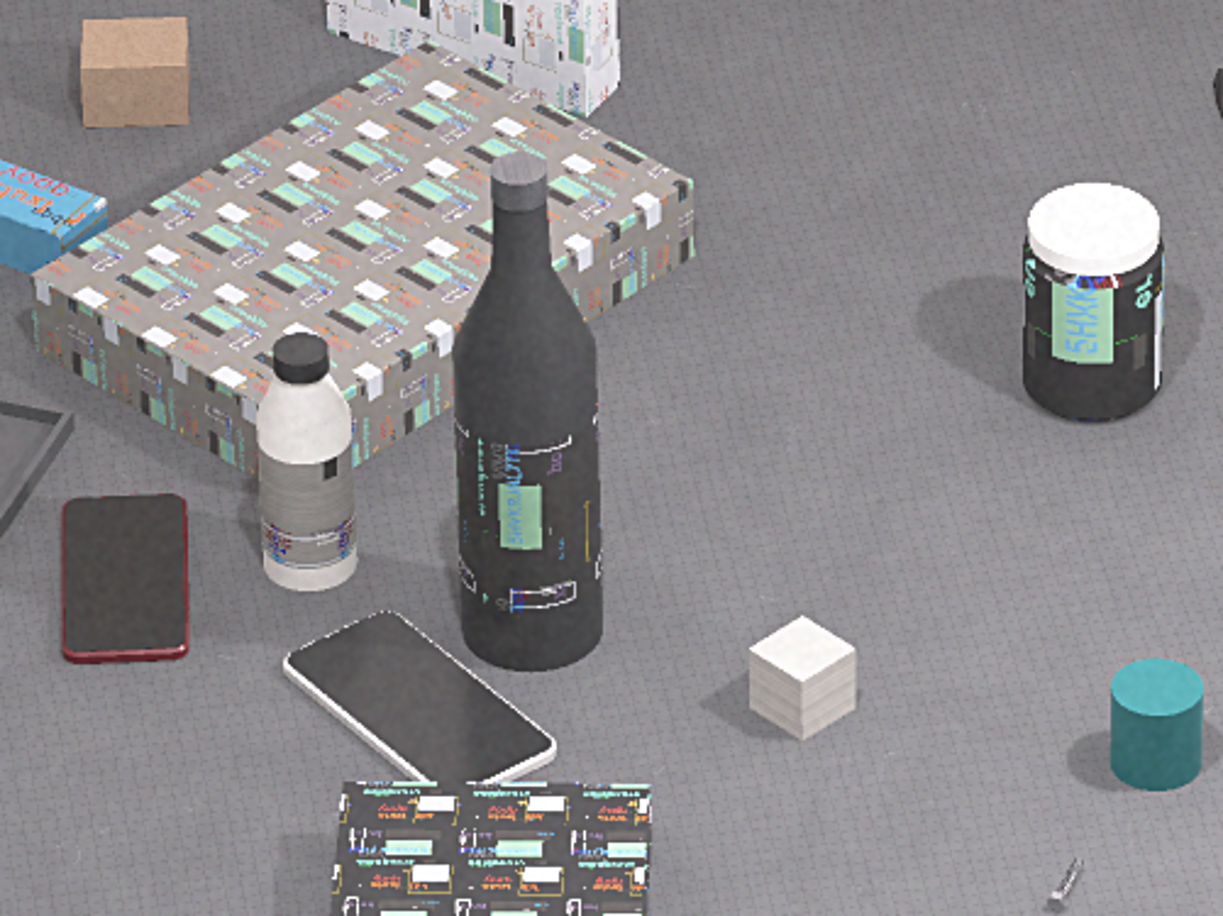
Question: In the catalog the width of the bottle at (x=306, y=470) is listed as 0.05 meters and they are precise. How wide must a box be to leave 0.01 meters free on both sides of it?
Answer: 0.07 meters

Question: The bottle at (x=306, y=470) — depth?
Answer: 5.07 meters

